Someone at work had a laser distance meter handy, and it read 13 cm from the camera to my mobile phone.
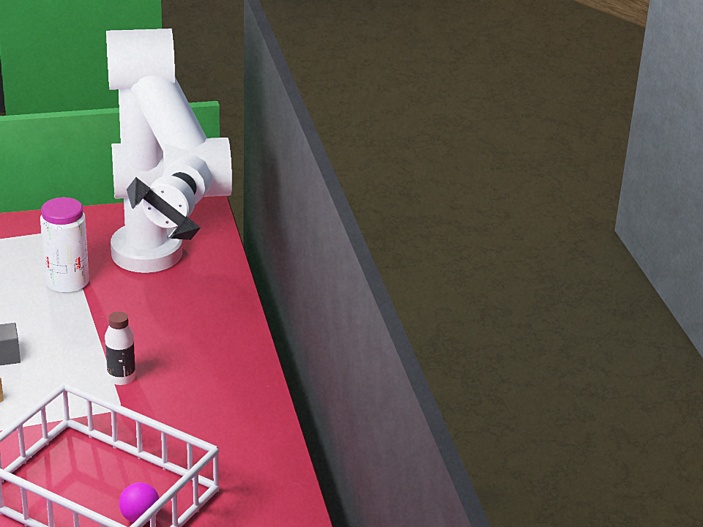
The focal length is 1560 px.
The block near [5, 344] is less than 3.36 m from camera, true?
yes
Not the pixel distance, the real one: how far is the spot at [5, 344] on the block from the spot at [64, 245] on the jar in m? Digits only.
0.22
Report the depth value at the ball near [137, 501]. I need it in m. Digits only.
2.16
